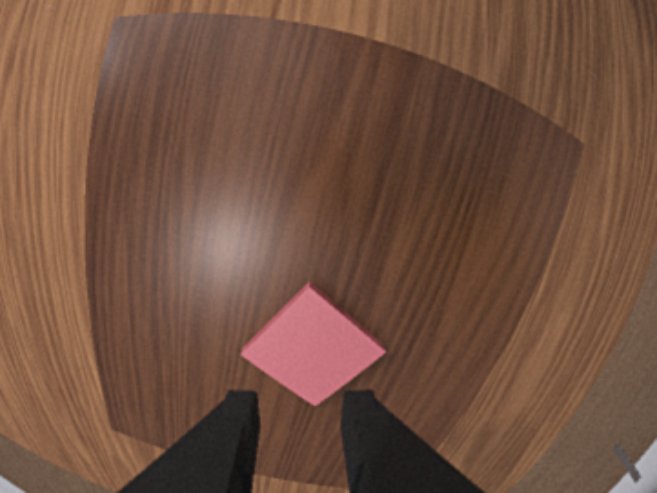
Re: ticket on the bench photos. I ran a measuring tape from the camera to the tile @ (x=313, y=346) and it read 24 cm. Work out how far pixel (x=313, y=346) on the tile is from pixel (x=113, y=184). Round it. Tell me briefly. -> 21 cm
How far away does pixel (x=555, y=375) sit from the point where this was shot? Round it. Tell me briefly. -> Depth: 28 cm.
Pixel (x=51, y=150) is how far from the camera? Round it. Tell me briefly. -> It's 19 cm away.
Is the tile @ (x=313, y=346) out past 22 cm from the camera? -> Yes
